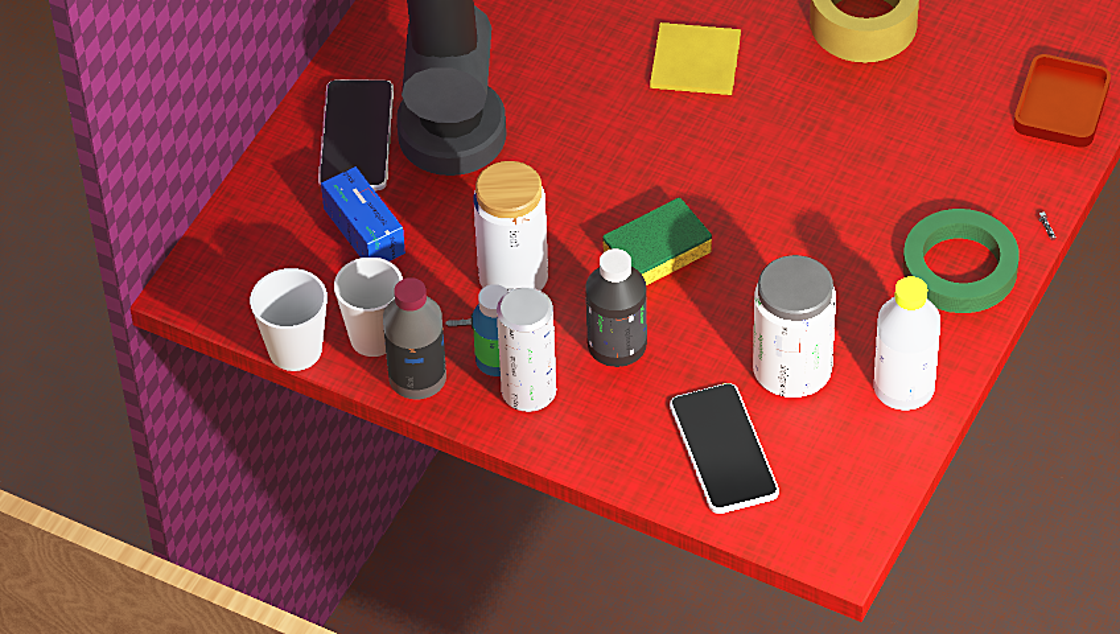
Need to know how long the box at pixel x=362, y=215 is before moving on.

Around 0.1 m

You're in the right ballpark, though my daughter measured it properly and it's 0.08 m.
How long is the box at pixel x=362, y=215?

0.08 m

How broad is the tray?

Around 0.07 m

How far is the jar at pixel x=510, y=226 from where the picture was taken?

Around 2.9 m

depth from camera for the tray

Around 3.09 m

